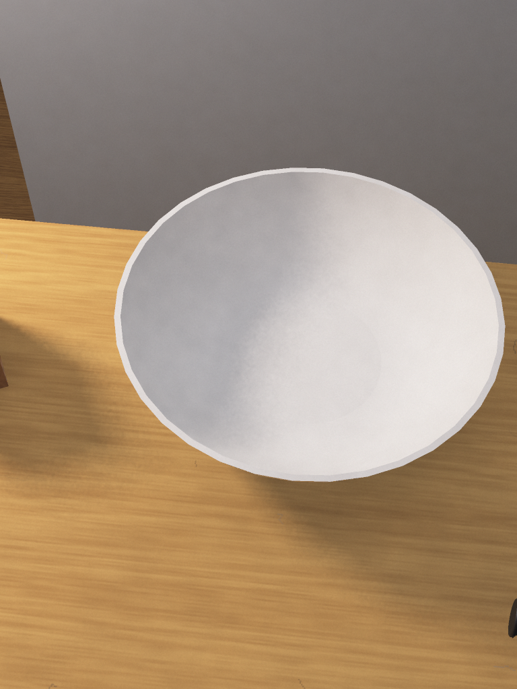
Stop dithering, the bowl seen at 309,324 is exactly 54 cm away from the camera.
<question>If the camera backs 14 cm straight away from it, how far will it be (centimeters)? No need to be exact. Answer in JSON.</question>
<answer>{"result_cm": 68}</answer>
